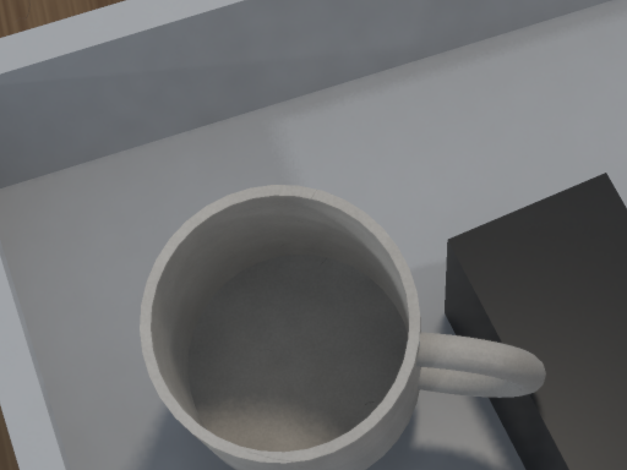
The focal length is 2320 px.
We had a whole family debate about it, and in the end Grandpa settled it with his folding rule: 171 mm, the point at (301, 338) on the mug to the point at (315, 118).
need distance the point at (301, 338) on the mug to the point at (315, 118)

171 mm.

